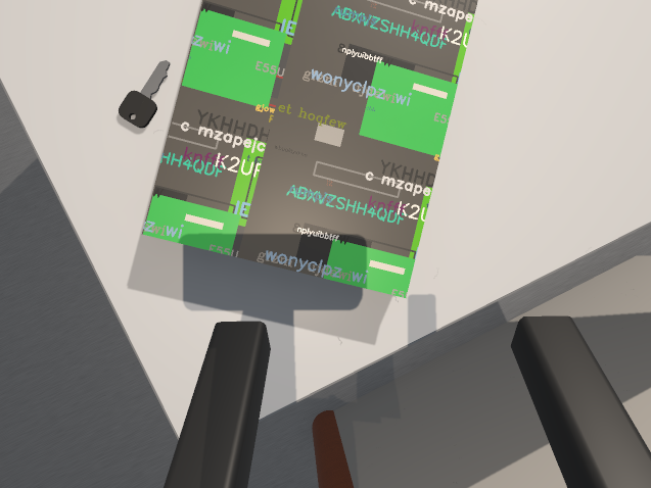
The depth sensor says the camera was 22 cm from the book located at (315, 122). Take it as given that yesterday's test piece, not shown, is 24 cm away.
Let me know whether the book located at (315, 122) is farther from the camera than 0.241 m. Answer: No
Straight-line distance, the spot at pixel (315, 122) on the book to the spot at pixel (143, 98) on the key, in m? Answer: 0.094
